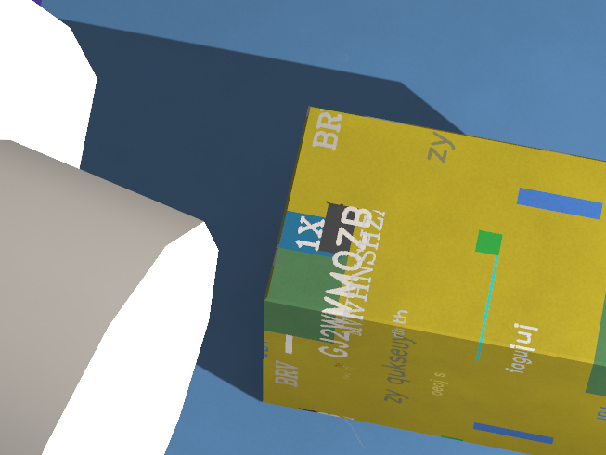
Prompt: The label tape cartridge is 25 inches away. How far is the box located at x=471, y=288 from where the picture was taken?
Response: around 32 inches

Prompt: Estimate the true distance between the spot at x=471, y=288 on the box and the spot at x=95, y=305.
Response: around 13.8 inches

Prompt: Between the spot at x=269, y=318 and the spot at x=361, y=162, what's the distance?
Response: around 2.2 inches

